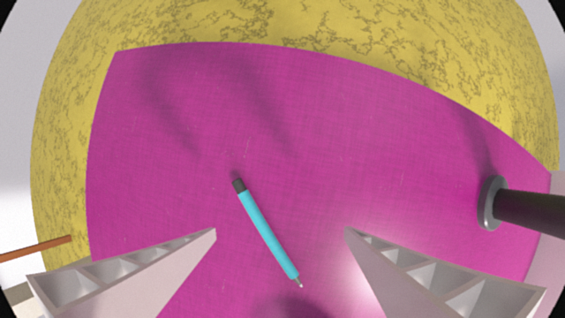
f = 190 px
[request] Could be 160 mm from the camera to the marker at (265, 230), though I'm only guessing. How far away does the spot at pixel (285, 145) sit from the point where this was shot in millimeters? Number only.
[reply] 197
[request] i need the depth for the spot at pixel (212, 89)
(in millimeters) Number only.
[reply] 204
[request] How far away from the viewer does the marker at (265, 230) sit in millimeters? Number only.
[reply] 185
